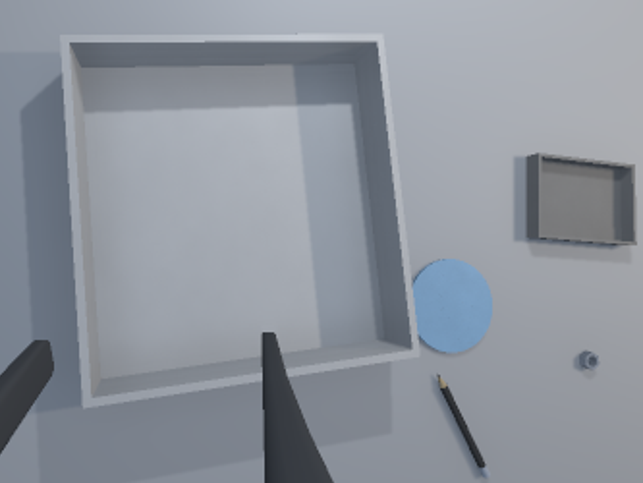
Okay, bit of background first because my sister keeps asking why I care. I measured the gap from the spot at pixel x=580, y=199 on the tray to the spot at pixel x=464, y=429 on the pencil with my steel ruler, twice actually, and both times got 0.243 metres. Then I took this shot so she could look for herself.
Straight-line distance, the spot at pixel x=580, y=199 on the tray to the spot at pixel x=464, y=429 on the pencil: 0.243 metres.
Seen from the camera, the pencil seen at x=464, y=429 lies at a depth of 0.438 metres.
